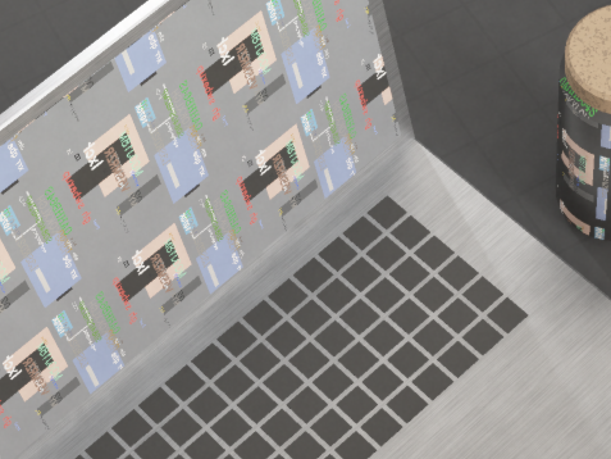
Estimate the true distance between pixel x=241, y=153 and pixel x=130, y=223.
around 2.9 inches
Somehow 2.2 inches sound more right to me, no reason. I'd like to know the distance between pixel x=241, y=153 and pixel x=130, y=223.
around 2.9 inches
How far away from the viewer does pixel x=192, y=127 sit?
around 38.6 inches
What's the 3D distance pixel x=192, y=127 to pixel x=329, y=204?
around 5.5 inches
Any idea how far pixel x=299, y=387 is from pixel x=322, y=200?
around 4.5 inches
